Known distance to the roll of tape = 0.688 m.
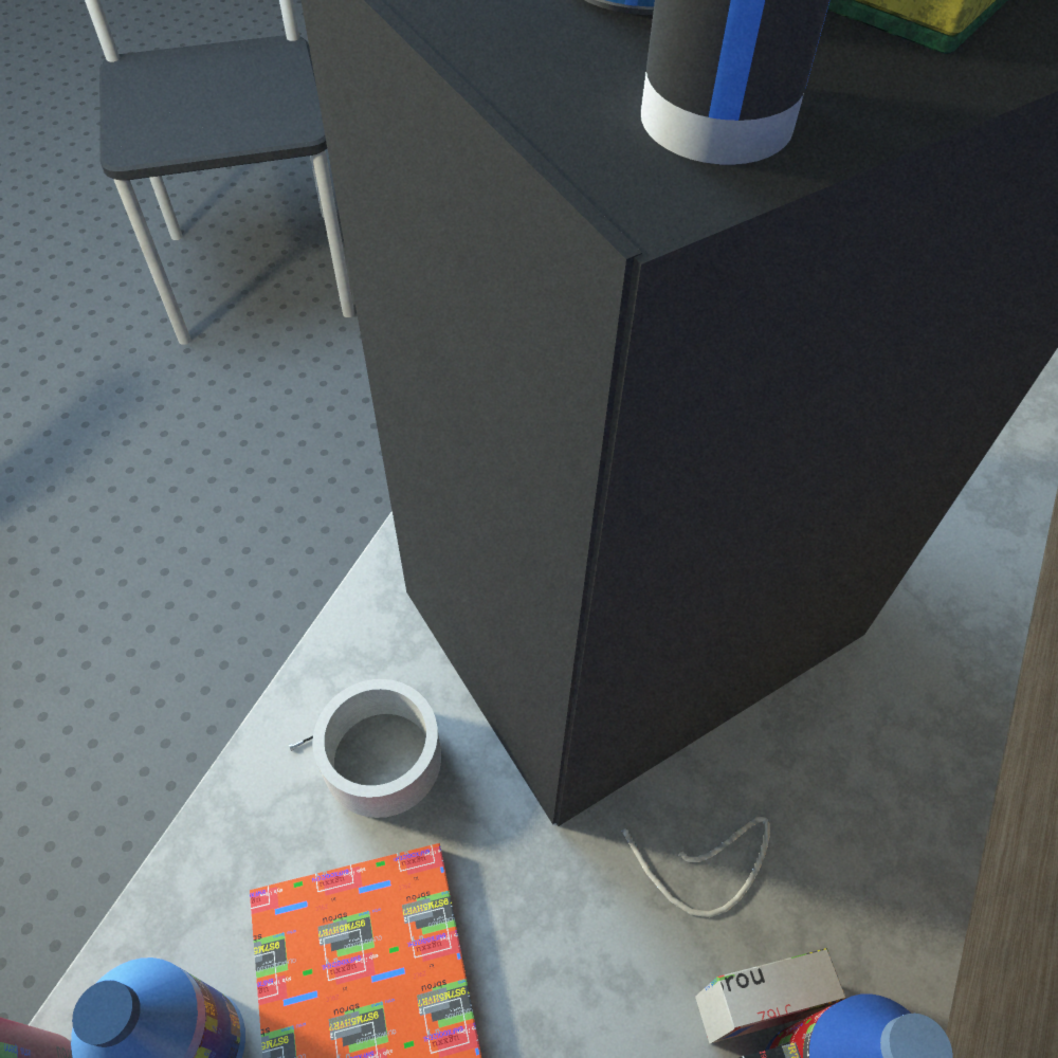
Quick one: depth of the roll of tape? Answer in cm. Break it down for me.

Depth ~ 68.8 cm (as stated)
So the depth is 68.8 cm.
